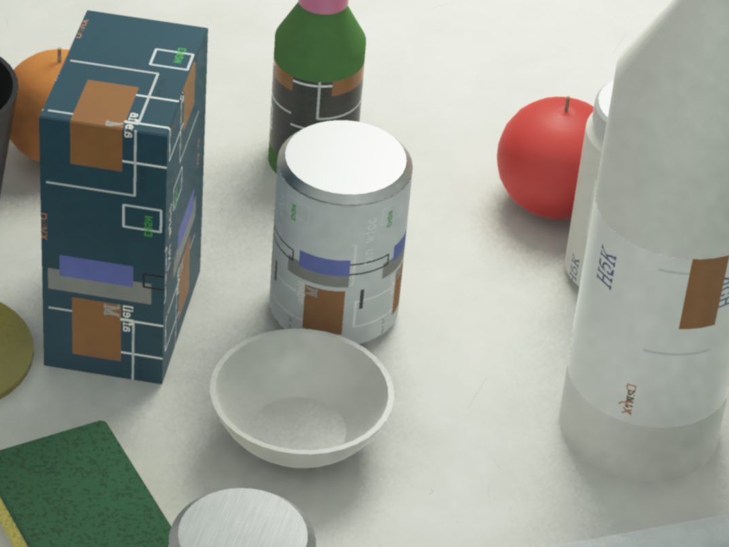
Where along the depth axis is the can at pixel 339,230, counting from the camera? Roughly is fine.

4 ft

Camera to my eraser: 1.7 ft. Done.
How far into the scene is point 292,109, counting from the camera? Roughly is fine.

5 ft

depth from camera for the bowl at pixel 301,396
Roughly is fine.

4 ft

